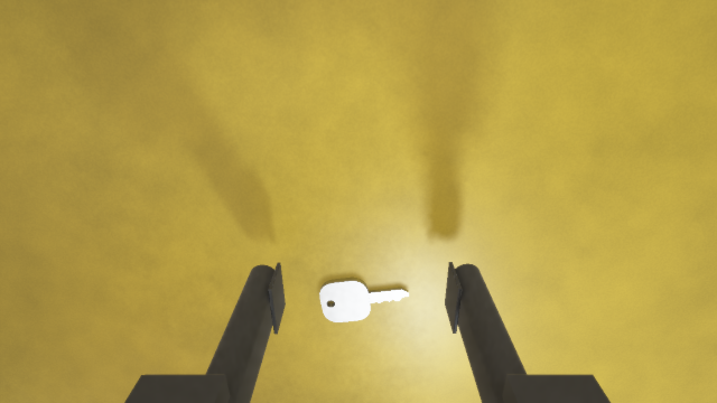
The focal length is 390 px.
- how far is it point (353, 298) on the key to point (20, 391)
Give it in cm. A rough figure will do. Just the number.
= 19
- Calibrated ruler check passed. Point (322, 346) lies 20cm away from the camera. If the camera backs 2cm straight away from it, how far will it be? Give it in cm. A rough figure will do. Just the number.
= 22
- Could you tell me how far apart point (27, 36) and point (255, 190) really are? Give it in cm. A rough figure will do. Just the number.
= 10
